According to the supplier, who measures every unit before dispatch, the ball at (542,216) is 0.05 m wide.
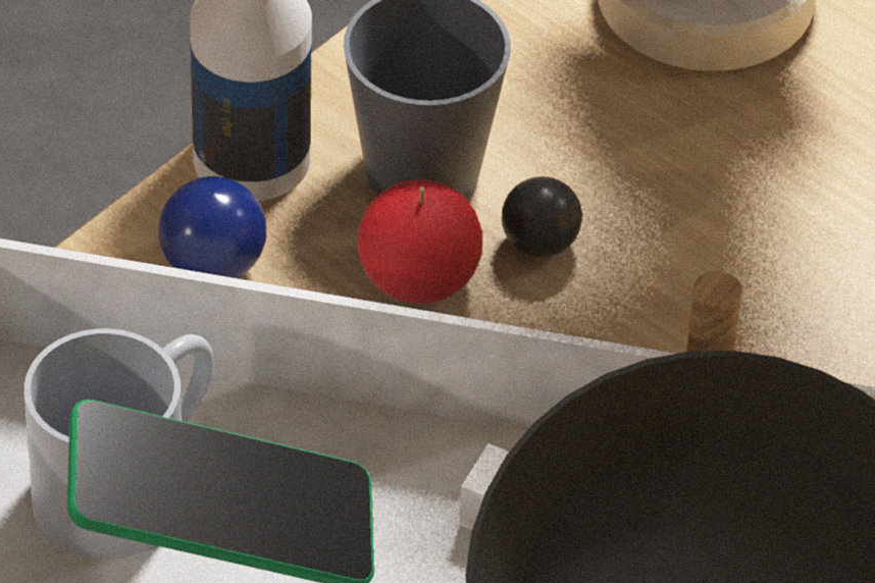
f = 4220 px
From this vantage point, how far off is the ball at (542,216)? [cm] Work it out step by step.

Actual size = 5.0 cm (as stated)
Edges: (501, 217), (581, 217)
Size in pixels = 581 - 501 = 80 px
Distance = focal length · actual size / size in pixels = 4220 · 5.0 / 80 = 263.8 cm
